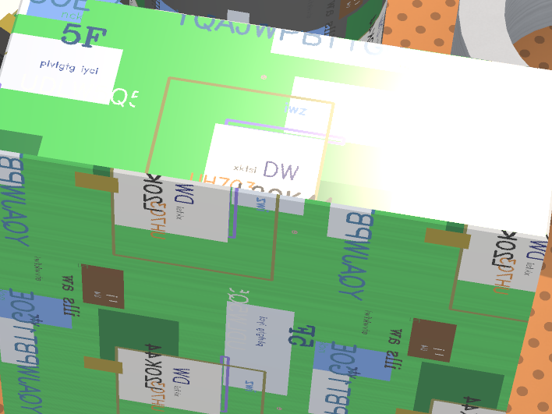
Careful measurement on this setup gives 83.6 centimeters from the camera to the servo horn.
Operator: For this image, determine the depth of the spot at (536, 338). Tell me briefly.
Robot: That's 84.6 centimeters.
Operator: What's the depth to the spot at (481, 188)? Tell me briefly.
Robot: Around 63.5 centimeters.
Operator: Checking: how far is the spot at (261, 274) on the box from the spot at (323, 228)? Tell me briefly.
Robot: About 3.1 centimeters.
